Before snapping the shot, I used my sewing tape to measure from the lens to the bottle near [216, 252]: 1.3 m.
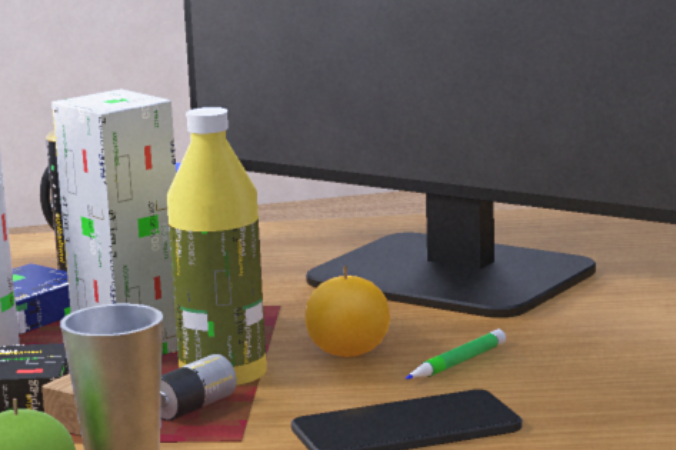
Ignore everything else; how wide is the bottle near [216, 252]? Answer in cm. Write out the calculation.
Depth = 130.0 cm (your figure)
Opposite edges: (170, 249), (258, 244)
Size in the image = sqrt((258 - 170)^2 + (249 - 244)^2) = 88 px
Focal length: about 1770 px
True size = depth * size in the image / focal length = 130.0 * 88 / 1770 = 6.5 cm
